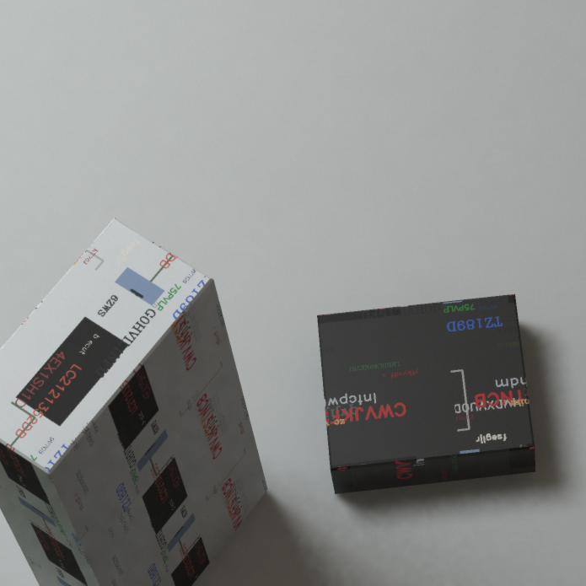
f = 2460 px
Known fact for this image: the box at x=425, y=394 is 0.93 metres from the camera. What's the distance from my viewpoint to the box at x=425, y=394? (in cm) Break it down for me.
Distance from the camera = 93.0 cm (as stated)
No estimate is needed, so the answer is 93.0 cm.
